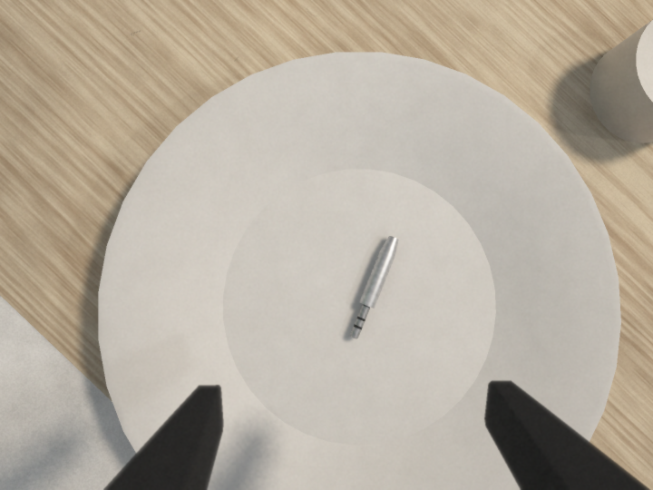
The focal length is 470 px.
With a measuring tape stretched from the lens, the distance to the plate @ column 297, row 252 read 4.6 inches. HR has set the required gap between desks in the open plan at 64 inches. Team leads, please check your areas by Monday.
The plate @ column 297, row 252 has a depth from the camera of 4.6 inches.
